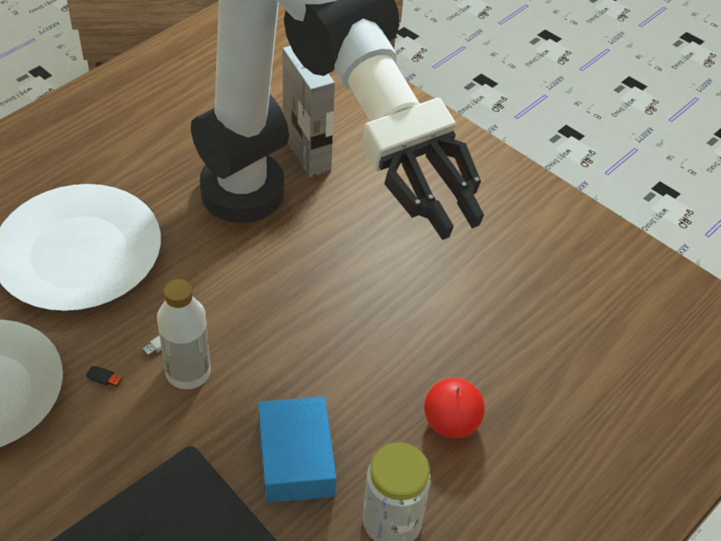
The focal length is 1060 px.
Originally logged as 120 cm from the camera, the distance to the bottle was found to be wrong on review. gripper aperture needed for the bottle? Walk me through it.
Depth ≈ 118.3 cm
Edges: (159, 337), (206, 330)
Size in the image = √((206 - 159)² + (337 - 330)²) = 48 px
Real size = depth · size in the image / focal length = 118.3 · 48 / 1060 = 5.4 cm
